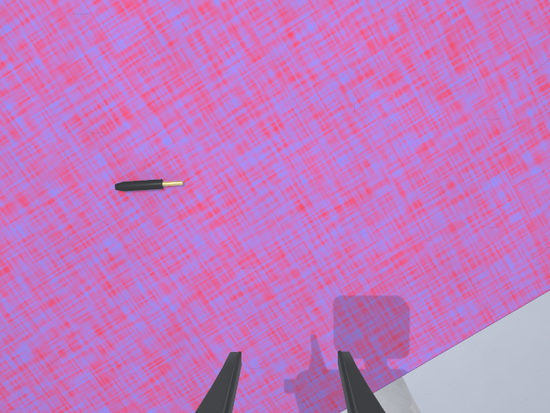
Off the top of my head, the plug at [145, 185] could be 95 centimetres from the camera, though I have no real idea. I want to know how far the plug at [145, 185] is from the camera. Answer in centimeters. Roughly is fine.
roughly 41 centimetres

